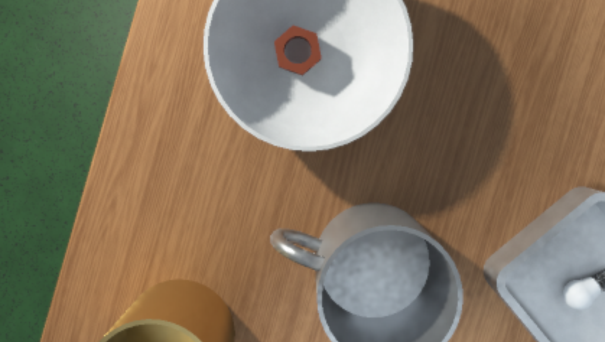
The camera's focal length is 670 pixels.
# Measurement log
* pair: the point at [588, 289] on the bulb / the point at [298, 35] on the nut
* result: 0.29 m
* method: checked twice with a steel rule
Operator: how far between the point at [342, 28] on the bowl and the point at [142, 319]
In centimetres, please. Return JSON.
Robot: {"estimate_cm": 25.5}
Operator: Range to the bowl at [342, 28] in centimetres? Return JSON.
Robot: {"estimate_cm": 51.2}
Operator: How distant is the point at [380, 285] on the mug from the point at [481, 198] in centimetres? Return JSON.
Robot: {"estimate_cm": 10.4}
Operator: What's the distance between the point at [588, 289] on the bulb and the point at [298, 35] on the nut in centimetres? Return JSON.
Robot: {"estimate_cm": 29}
